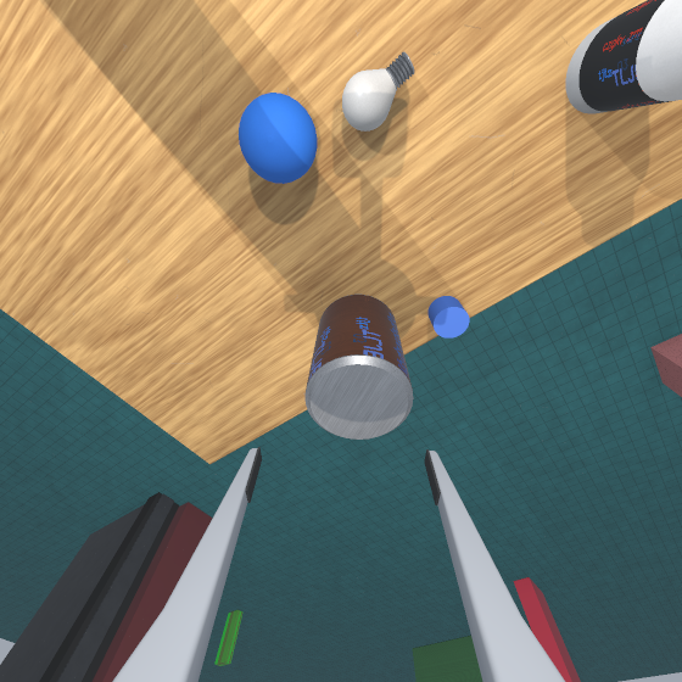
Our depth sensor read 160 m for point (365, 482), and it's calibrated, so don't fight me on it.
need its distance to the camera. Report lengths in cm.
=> That 160 m doesn't fit this picture. I'd estimate 155.6 centimetres.
